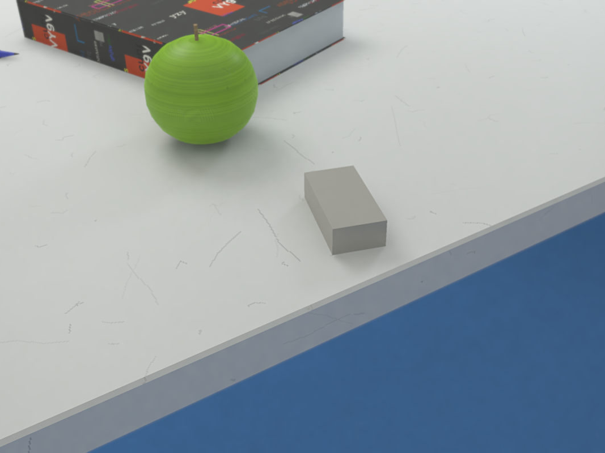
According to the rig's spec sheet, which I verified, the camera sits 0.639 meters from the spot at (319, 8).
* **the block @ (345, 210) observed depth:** 0.426 meters
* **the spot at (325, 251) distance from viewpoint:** 0.424 meters
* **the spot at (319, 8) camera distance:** 0.639 meters
